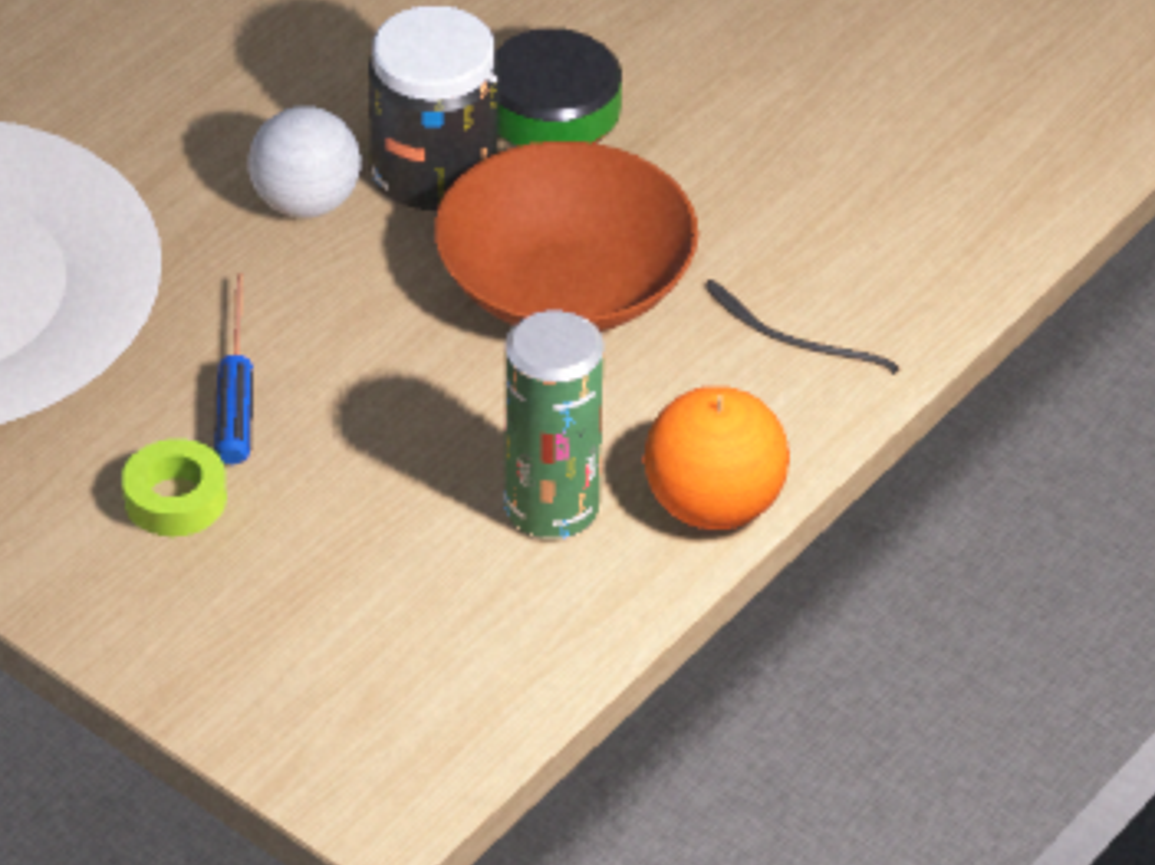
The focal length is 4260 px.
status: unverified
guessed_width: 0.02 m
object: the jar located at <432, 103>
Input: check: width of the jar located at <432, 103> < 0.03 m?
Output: Nope
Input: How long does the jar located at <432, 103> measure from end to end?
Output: 0.12 m
